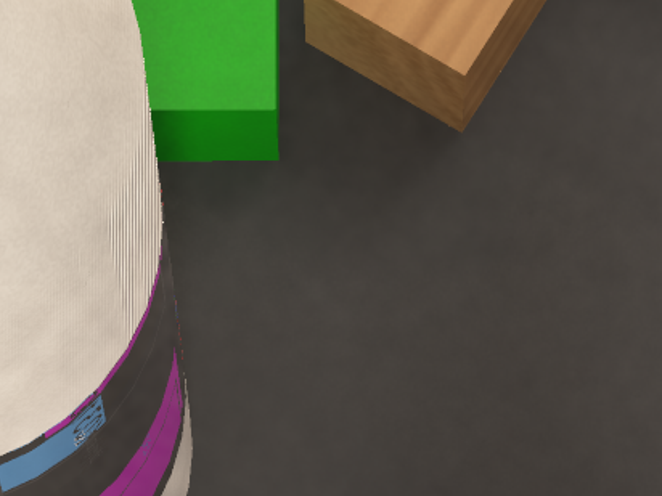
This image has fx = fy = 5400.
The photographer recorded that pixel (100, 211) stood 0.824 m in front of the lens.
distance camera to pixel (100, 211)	0.824 m
